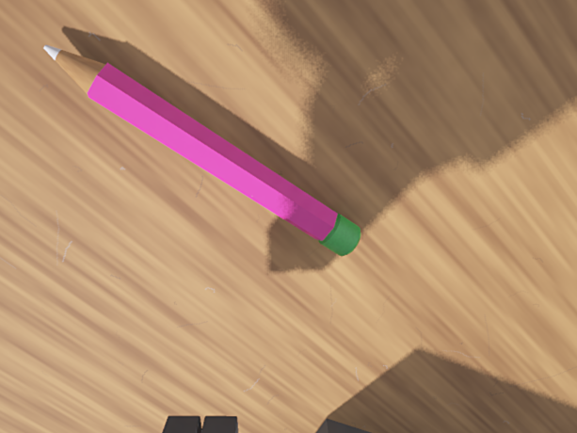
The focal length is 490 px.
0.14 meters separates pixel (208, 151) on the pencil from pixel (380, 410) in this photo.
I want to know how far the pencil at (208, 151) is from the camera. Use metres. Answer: That's 0.147 meters.
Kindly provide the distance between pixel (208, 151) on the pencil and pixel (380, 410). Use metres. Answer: It comes to 0.14 meters.
